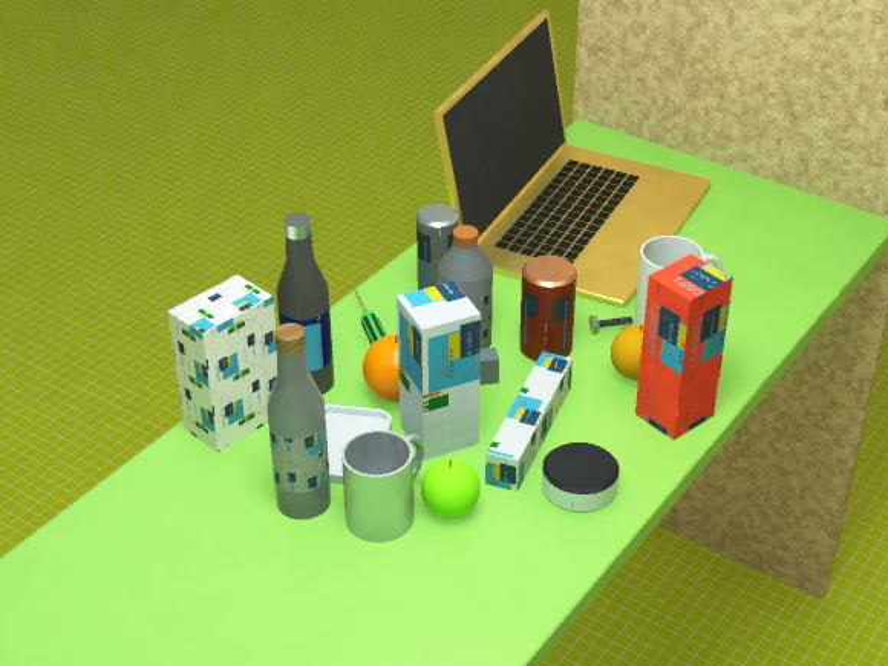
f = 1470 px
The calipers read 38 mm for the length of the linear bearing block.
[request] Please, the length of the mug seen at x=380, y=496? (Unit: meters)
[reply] 0.12 metres
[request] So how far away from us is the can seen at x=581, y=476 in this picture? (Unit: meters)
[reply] 1.6 metres
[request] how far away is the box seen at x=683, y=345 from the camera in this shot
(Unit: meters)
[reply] 1.62 metres
